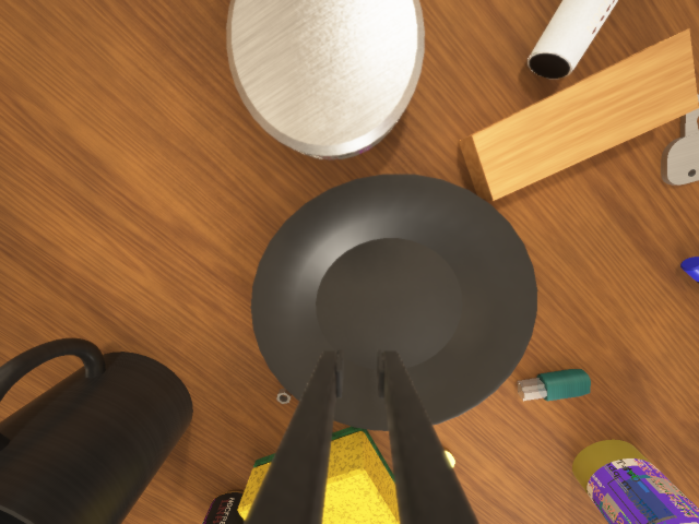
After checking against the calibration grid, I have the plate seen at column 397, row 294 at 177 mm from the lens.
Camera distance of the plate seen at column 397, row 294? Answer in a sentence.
It's 177 mm away.
